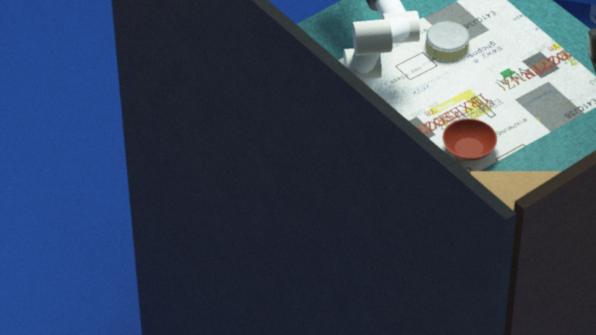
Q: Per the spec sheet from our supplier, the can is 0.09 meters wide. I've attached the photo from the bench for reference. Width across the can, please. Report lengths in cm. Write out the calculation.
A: Actual span ≈ 9.0 cm (as stated)
There's nothing to calculate: the width is 9.0 cm.
